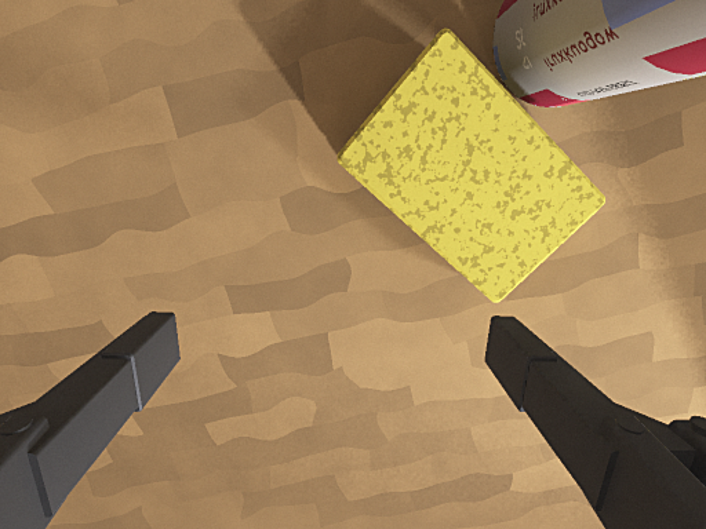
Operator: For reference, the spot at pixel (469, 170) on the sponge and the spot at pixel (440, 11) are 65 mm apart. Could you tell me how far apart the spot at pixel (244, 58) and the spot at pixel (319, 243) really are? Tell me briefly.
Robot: Straight line: 80 mm.
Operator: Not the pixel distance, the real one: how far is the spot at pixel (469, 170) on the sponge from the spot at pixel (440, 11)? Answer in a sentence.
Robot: I get 65 mm.
